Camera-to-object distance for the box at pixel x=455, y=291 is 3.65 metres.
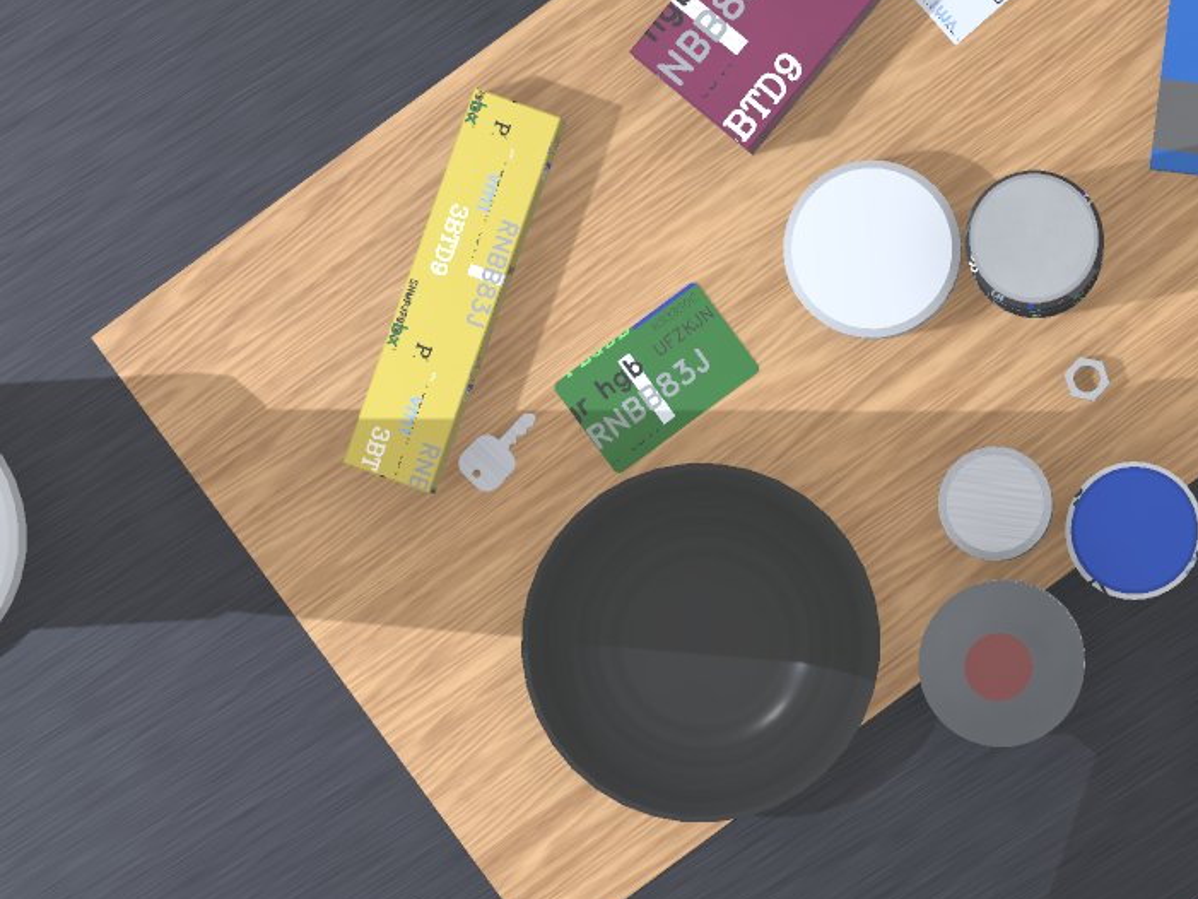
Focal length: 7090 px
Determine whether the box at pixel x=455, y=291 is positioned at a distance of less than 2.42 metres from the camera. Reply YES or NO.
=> NO
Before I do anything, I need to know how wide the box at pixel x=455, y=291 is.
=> 0.05 metres
